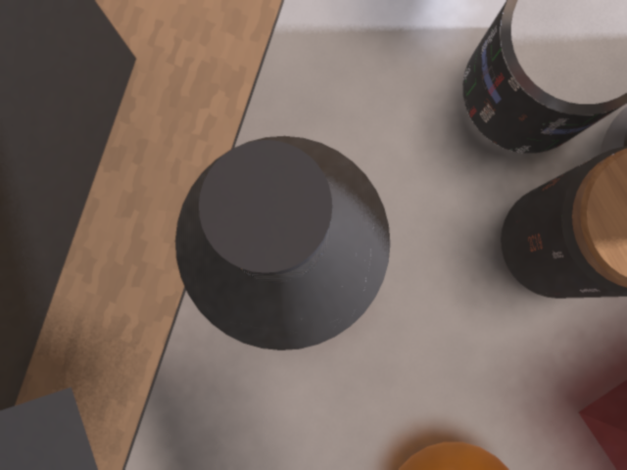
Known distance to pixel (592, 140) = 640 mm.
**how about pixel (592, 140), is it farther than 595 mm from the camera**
Yes.

